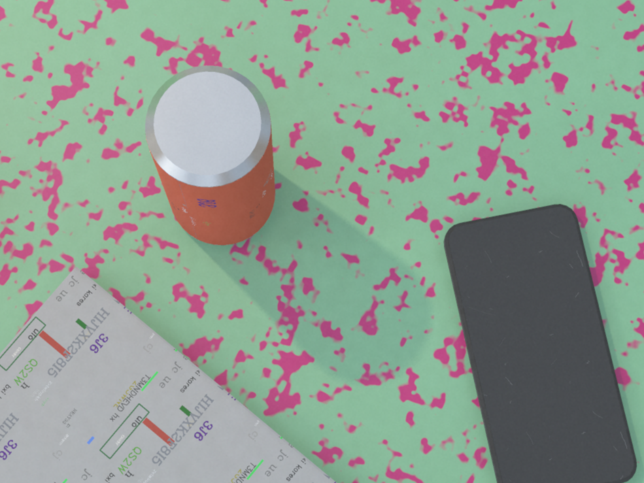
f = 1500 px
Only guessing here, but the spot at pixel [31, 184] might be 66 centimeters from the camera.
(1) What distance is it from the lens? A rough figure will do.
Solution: Close to 76 centimeters.
